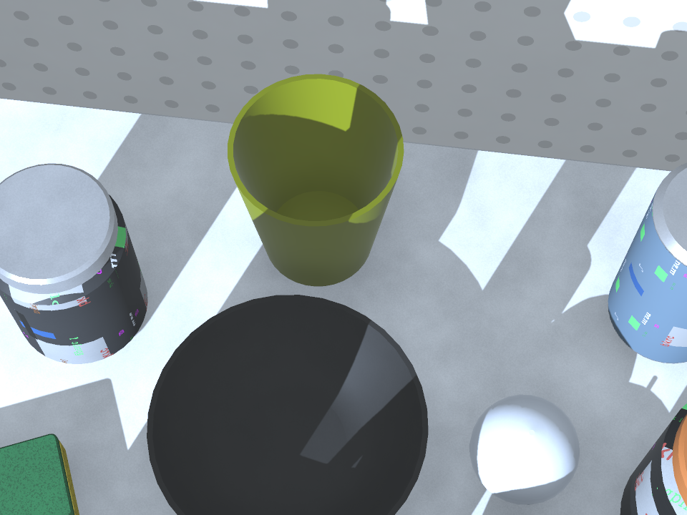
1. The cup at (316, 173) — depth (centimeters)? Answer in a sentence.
The distance from the camera to the cup at (316, 173) is 73.5 cm.
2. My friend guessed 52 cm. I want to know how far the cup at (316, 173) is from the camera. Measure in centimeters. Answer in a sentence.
The range from the camera to the cup at (316, 173) is 73.5 cm.
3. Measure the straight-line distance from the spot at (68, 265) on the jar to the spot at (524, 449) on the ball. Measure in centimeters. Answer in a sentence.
Going straight from the spot at (68, 265) on the jar to the spot at (524, 449) on the ball covers 24.3 cm.
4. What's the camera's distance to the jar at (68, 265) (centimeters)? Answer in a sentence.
The z-distance from the camera to the jar at (68, 265) is 61.3 cm.
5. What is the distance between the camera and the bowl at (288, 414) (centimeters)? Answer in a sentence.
The bowl at (288, 414) has a depth from the camera of 68.9 cm.
